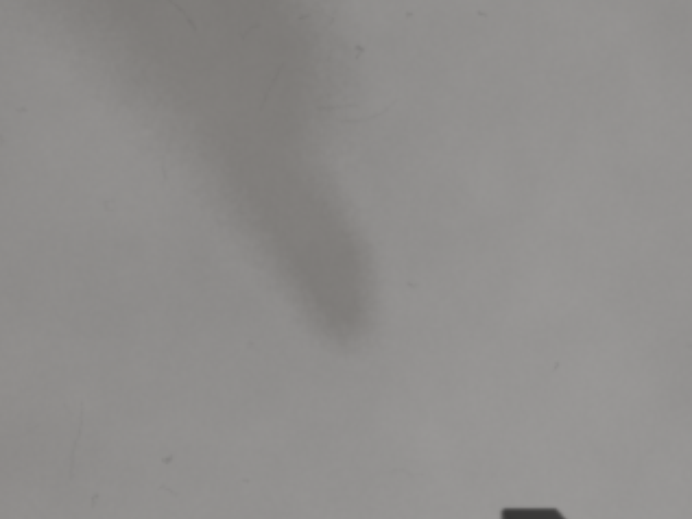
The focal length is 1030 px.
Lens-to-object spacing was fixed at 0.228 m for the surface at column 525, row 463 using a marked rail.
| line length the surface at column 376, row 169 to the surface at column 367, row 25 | 0.031 m |
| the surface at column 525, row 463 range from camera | 0.228 m |
